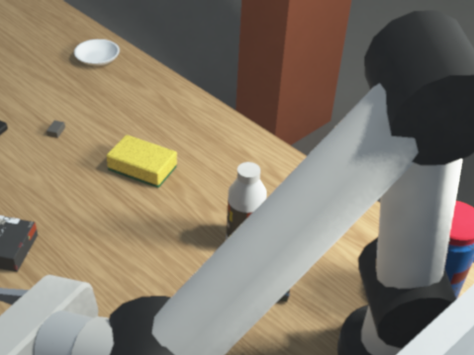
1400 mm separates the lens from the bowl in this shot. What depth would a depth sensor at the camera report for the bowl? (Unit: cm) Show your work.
Distance ≈ 140.0 cm (your figure)
No estimate is needed, so the answer is 140.0 cm.
